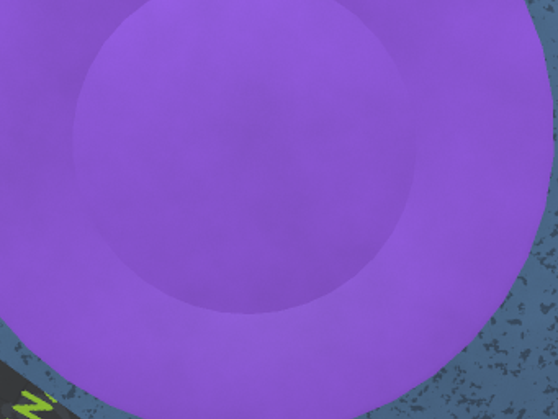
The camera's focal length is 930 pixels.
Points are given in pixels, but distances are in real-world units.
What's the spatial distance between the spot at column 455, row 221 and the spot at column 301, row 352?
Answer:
3.5 inches
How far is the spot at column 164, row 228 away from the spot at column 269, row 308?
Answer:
2.3 inches
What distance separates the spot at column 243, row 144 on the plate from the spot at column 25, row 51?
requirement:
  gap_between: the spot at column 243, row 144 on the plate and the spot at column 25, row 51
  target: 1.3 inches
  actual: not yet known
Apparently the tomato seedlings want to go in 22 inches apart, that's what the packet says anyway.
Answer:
3.7 inches
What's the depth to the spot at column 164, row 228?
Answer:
15.9 inches
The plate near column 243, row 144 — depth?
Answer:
15.5 inches
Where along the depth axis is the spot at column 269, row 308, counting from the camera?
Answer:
16.3 inches
